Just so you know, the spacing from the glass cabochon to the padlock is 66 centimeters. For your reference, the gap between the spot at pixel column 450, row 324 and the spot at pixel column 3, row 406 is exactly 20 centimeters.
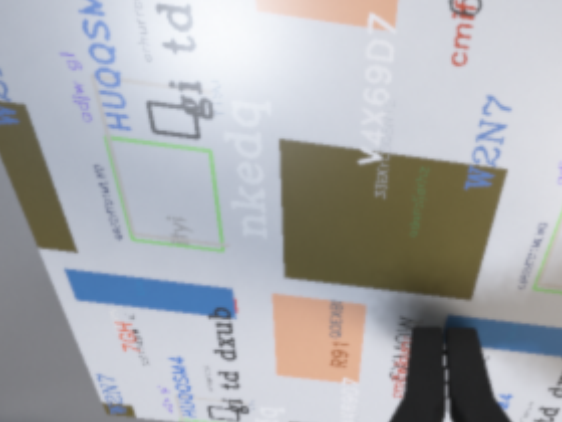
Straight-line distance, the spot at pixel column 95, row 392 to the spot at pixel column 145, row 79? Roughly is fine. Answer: In the real scene, the spot at pixel column 95, row 392 and the spot at pixel column 145, row 79 are separated by 14 centimeters, point to point.
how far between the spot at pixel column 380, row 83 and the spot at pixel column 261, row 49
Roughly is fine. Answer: The Euclidean distance from the spot at pixel column 380, row 83 to the spot at pixel column 261, row 49 measures 3 centimeters.
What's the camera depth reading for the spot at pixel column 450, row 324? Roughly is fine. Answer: The spot at pixel column 450, row 324 is at a depth of 14 centimeters.
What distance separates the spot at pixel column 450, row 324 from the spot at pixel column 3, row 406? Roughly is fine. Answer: Going straight from the spot at pixel column 450, row 324 to the spot at pixel column 3, row 406 covers 20 centimeters.
